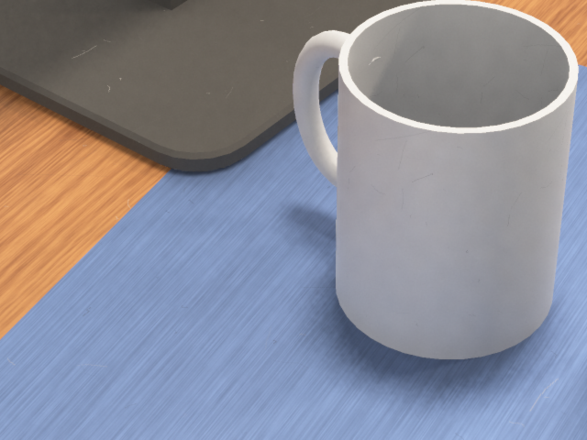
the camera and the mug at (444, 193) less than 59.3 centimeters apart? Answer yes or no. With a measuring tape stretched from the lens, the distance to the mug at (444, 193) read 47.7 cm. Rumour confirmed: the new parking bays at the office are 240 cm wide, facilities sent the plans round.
yes
